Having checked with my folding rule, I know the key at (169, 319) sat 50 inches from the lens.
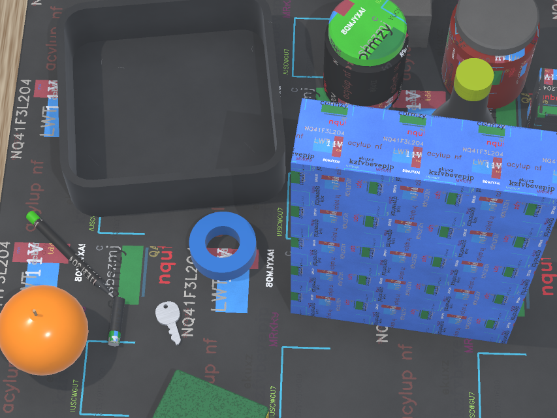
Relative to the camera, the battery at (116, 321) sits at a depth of 50 inches.
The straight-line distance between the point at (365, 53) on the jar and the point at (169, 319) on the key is 12 inches.
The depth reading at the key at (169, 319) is 50 inches.
